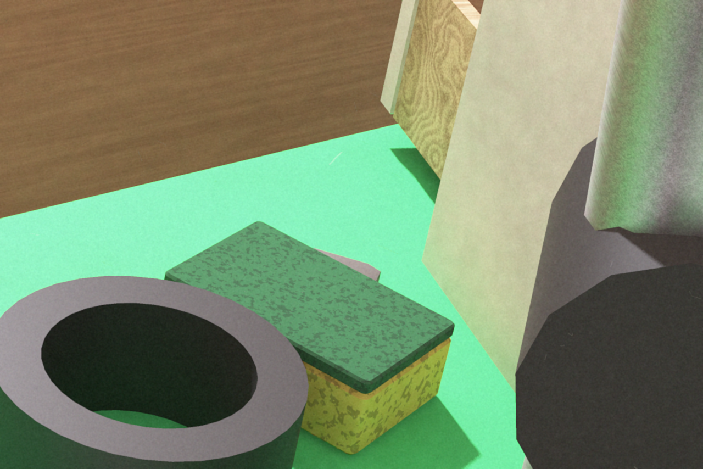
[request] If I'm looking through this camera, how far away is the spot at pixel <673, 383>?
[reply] 25.2 inches
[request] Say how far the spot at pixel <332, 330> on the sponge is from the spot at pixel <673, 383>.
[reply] 9.7 inches
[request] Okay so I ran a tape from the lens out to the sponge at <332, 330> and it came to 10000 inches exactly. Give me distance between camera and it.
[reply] Roughly 34.1 inches. The 10000 inches figure must have the wrong number or unit.
